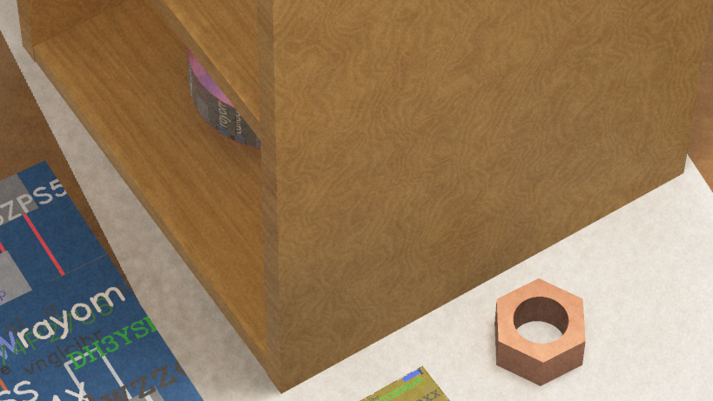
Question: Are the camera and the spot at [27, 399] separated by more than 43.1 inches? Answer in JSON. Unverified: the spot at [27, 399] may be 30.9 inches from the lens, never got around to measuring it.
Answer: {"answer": true}

